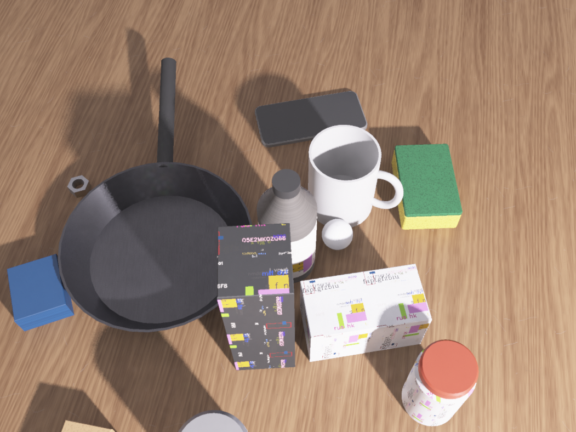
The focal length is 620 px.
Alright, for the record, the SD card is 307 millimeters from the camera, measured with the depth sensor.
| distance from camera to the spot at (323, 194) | 770 millimeters |
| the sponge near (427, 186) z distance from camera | 812 millimeters |
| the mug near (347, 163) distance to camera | 840 millimeters |
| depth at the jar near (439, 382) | 596 millimeters |
